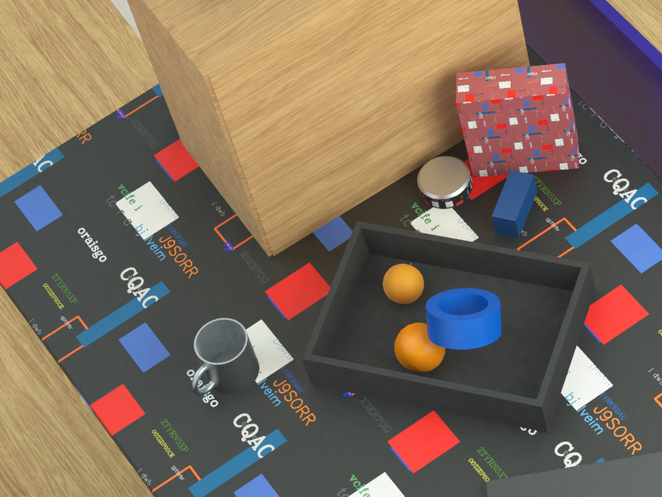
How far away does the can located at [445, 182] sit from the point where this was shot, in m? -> 4.04 metres
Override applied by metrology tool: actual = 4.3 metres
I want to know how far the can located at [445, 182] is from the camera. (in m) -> 4.3 metres
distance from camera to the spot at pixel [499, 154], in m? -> 4.29 metres
